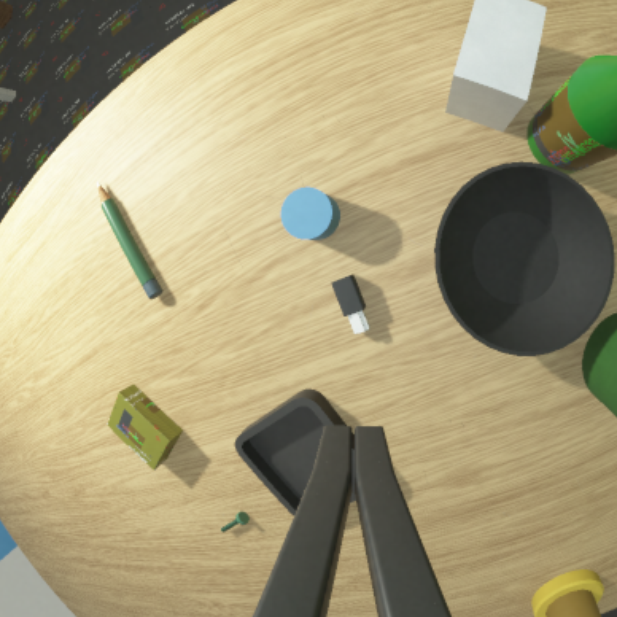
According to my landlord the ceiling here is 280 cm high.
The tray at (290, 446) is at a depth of 30.6 cm.
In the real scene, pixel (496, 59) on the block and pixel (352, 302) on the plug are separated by 18.9 cm, point to point.
